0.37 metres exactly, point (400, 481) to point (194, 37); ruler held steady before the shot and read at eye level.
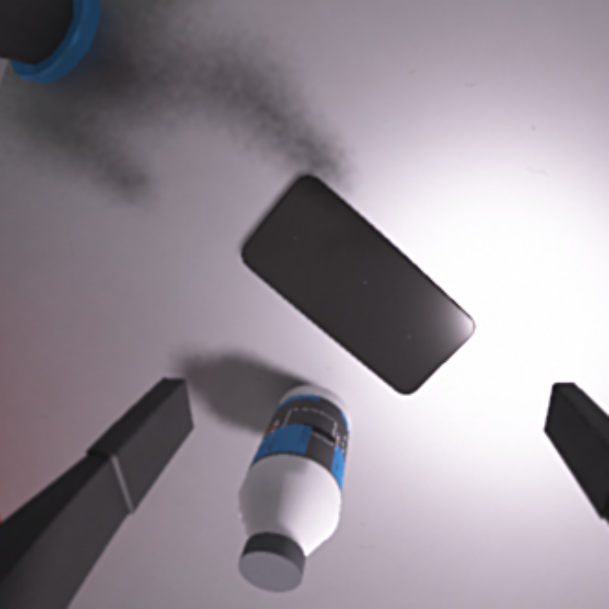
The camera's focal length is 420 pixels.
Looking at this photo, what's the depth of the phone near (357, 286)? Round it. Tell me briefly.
The range from the camera to the phone near (357, 286) is 0.27 metres.
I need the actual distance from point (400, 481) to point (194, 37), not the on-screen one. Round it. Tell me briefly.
As the crow flies, point (400, 481) to point (194, 37) is 0.37 metres.
